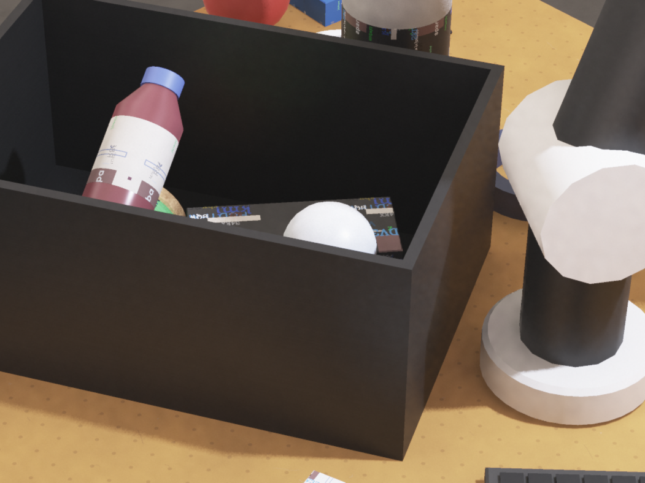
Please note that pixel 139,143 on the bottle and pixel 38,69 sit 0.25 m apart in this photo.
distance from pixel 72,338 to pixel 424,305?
0.32 m
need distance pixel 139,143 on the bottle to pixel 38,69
0.25 m
